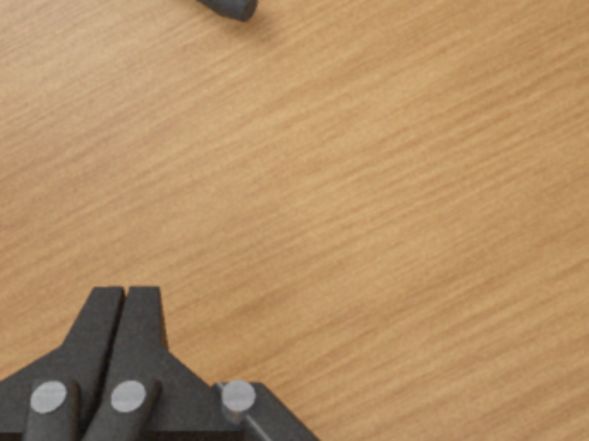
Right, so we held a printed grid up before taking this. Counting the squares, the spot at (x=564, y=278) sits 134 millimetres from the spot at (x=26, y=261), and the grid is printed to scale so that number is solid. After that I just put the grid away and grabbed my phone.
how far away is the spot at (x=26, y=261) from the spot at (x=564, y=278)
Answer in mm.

134 millimetres

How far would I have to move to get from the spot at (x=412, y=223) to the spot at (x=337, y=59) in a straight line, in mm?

about 48 millimetres

